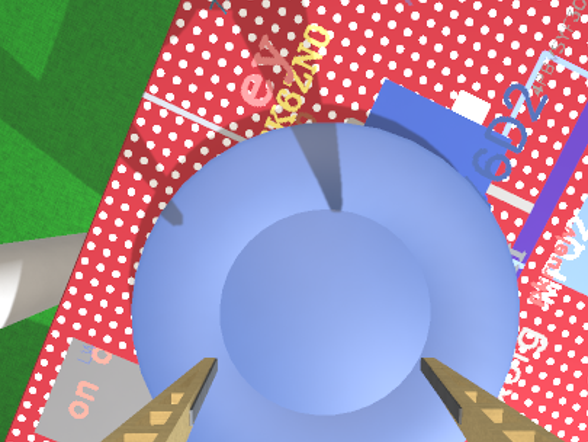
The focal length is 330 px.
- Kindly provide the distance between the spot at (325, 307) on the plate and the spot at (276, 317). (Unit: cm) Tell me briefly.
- Straight line: 3.3 centimeters.
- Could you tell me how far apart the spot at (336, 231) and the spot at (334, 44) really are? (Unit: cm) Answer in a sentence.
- It comes to 11.6 centimeters.
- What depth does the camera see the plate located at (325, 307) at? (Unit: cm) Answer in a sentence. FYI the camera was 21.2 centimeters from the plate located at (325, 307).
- The depth is 21.2 centimeters.
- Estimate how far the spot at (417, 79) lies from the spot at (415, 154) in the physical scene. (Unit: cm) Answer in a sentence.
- I get 5.1 centimeters.
